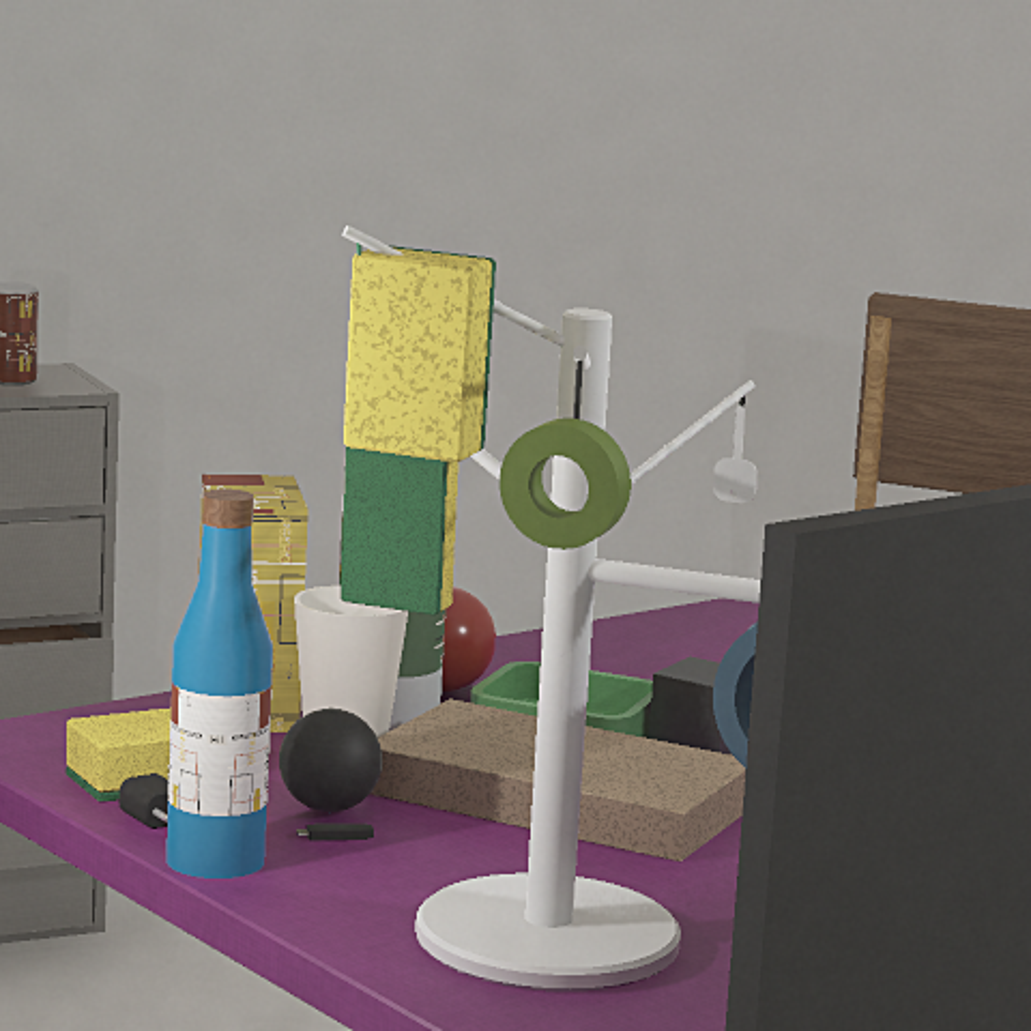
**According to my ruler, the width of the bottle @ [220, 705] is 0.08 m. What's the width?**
0.08 m.

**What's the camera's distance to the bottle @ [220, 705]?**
2.44 m.

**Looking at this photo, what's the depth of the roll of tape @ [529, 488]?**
2.06 m.

